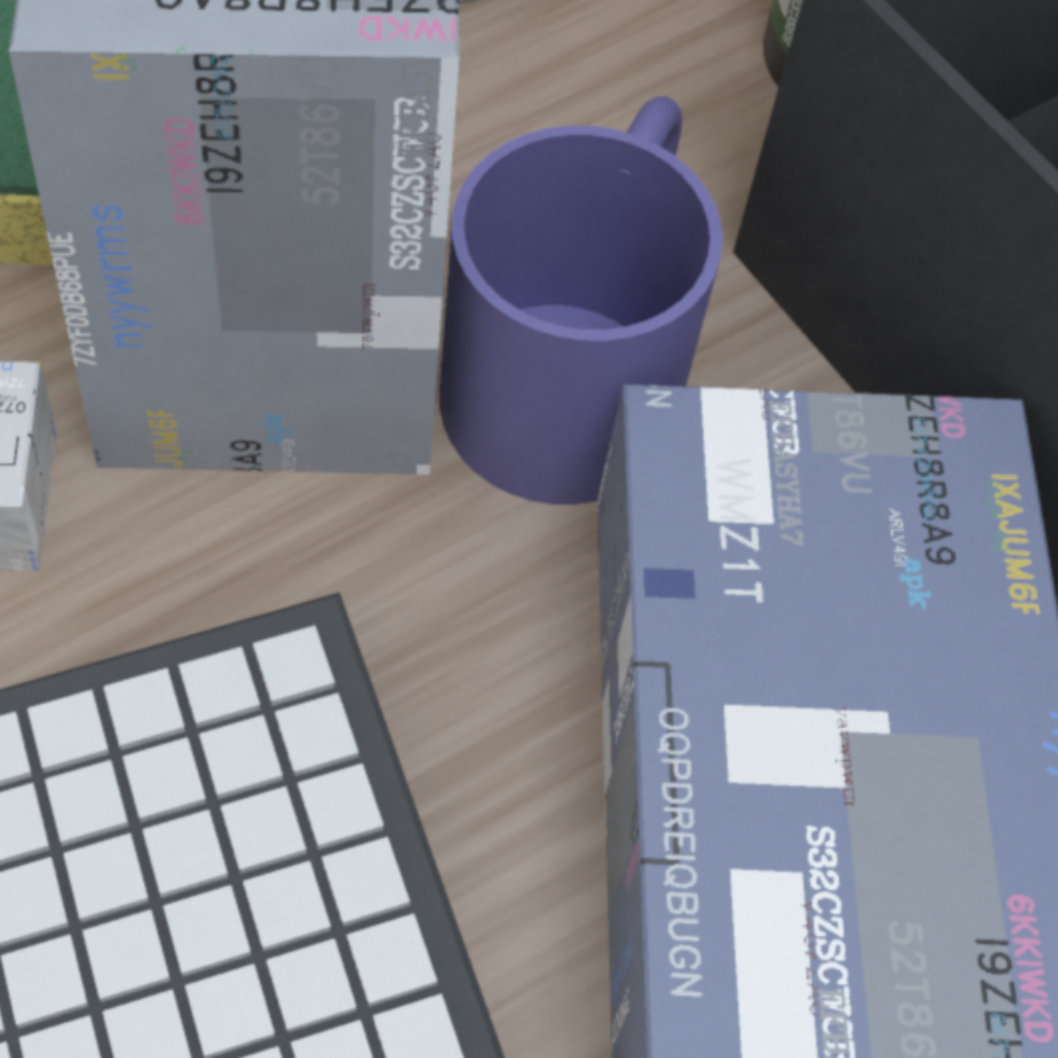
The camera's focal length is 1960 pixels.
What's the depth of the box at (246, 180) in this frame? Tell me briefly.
I'd say 42.5cm.

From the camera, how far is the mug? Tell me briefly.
Around 53.8cm.

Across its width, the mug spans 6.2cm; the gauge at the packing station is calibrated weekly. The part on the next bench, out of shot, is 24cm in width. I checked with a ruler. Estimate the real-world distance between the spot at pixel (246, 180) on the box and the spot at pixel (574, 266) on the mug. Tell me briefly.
14.4cm

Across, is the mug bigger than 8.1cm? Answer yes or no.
No

